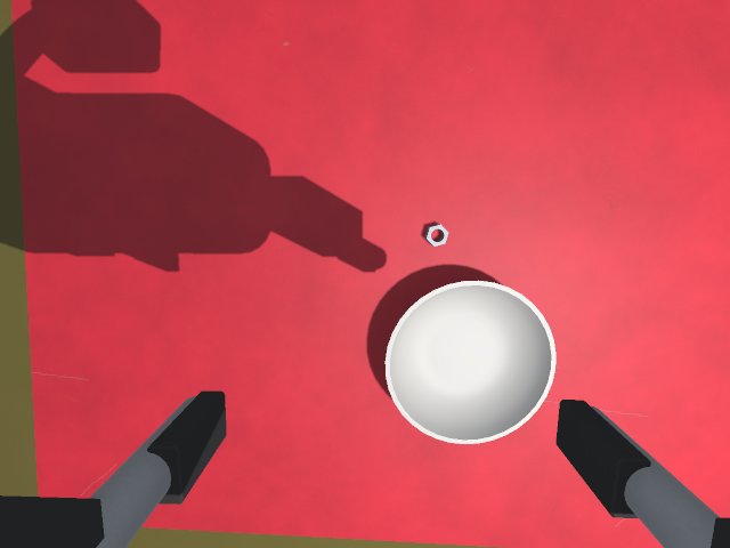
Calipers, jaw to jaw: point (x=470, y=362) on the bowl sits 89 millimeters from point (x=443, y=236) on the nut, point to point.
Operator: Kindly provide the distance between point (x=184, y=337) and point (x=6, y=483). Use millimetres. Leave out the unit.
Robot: 175
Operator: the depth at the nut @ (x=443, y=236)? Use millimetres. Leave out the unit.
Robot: 262
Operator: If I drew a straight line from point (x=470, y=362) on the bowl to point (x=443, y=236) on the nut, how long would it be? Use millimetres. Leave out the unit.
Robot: 89
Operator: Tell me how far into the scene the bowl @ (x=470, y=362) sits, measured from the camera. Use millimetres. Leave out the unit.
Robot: 276
